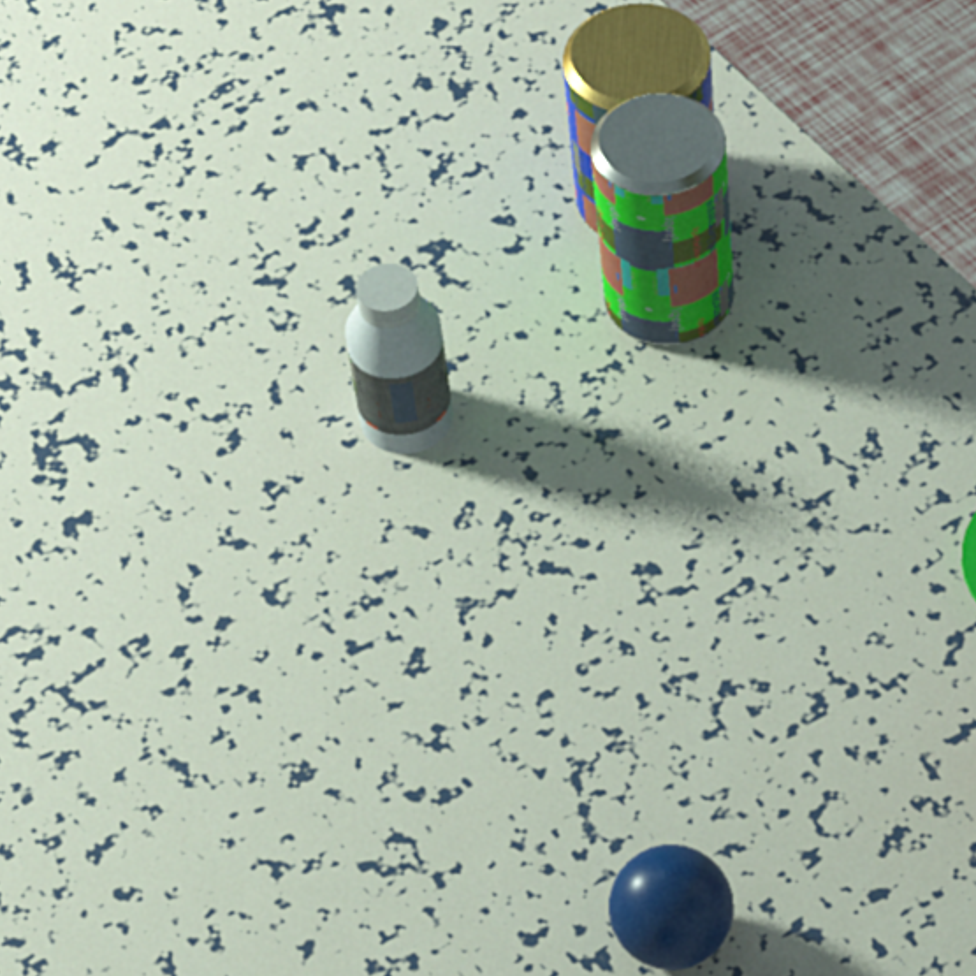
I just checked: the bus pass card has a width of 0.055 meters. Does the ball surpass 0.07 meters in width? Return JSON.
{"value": false}

